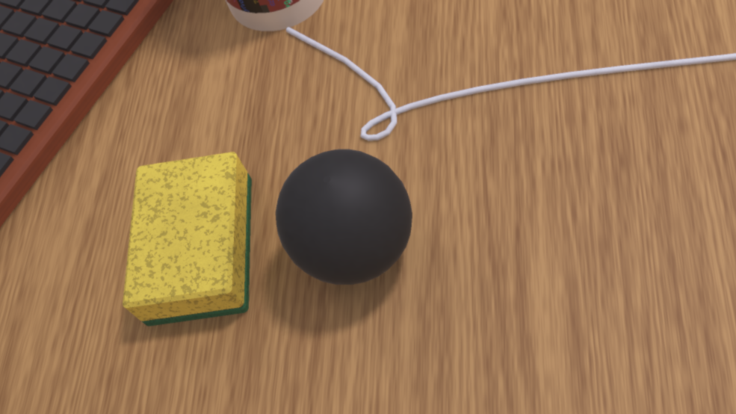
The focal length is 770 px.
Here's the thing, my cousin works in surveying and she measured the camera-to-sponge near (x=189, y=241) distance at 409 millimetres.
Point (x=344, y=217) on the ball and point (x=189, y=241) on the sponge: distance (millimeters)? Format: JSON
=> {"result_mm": 102}
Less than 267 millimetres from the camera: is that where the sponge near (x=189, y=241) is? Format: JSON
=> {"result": false}
